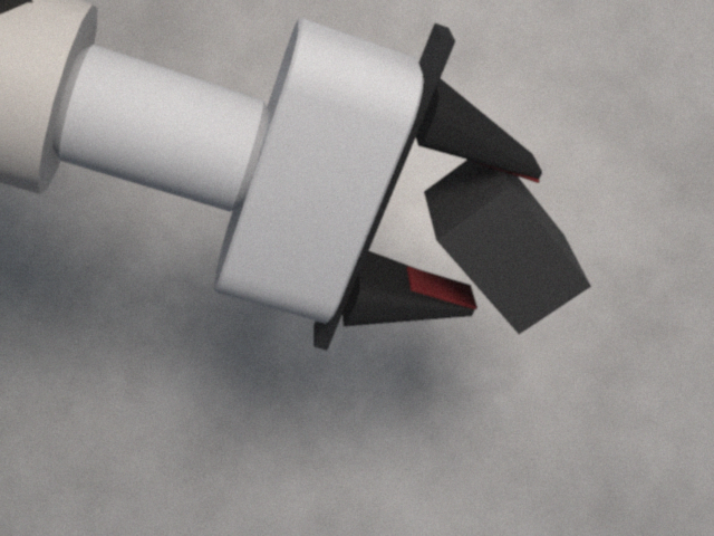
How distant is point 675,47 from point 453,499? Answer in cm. 32.9 cm
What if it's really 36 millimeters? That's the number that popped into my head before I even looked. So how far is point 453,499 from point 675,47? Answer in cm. 32.9 cm
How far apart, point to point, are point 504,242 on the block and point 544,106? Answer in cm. 30.8 cm
